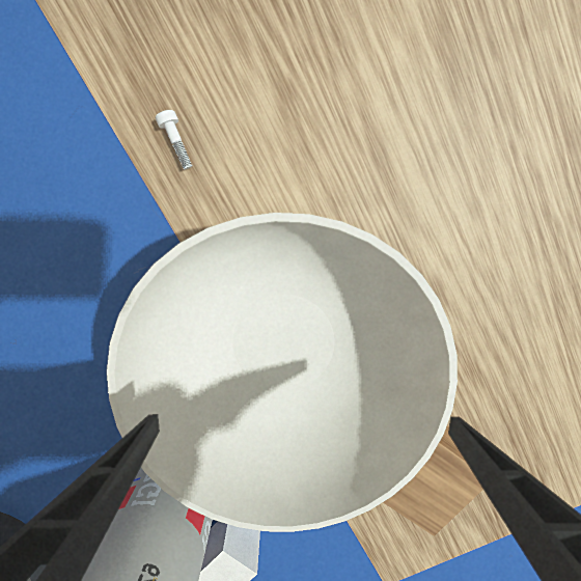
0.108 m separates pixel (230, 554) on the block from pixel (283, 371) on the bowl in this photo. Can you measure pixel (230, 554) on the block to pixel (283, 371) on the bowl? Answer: 0.108 m
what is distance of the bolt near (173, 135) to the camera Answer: about 0.163 m
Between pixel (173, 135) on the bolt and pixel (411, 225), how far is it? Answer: about 0.125 m
